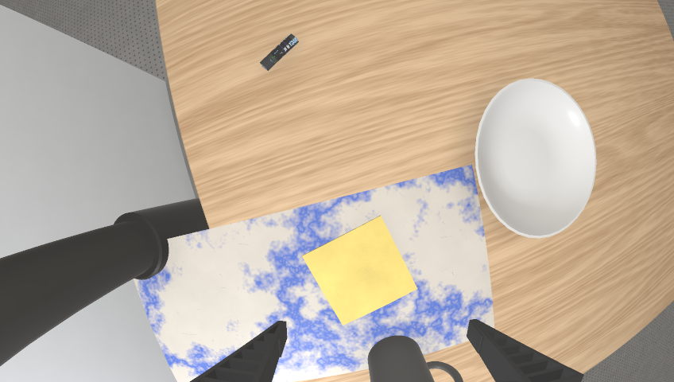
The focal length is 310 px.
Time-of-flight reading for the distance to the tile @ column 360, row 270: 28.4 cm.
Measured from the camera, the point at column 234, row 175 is 28.2 cm away.
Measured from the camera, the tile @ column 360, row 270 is 28.4 cm away.
